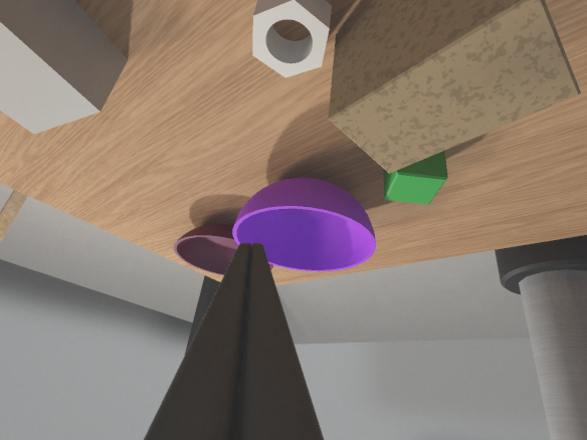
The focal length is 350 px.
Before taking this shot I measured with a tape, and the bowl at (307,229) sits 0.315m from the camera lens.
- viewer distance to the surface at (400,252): 0.359m.
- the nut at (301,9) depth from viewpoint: 0.142m.
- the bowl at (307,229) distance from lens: 0.315m.
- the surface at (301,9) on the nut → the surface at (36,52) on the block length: 0.113m.
